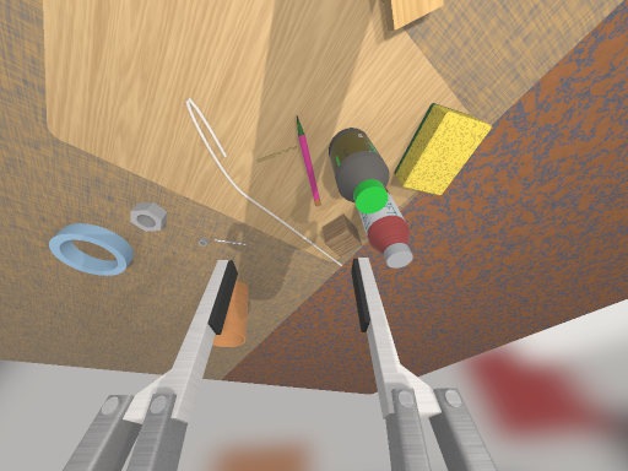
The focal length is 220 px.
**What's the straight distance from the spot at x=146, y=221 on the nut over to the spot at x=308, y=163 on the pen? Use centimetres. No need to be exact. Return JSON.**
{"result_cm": 26}

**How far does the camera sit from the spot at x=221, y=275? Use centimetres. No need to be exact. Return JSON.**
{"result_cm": 11}

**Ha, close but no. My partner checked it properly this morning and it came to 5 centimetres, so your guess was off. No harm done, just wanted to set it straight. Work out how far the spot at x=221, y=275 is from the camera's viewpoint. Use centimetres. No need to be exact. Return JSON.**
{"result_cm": 5}

